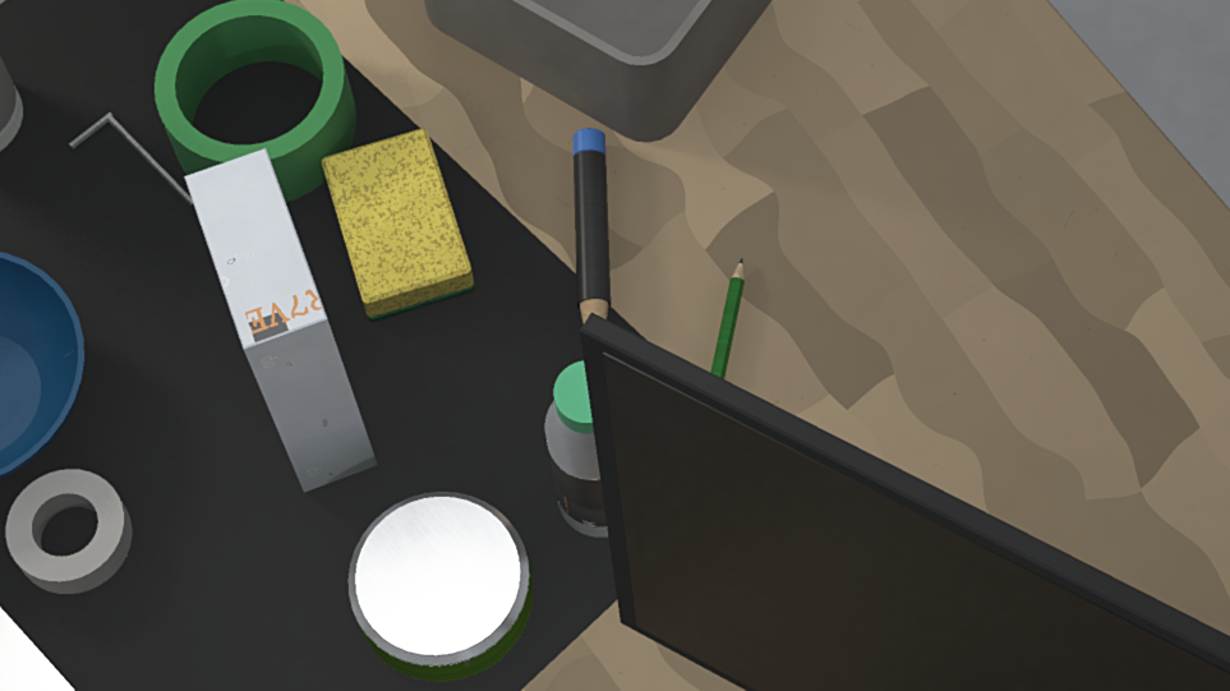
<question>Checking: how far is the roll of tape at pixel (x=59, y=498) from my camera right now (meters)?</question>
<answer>1.29 meters or so.</answer>
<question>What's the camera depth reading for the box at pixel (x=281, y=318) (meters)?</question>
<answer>It's roughly 1.15 meters from the lens.</answer>
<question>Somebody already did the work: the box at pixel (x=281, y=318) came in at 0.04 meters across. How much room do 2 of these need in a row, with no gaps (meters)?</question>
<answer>That comes to 0.08 meters.</answer>
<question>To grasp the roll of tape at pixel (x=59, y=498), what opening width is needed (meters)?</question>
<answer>0.06 meters</answer>
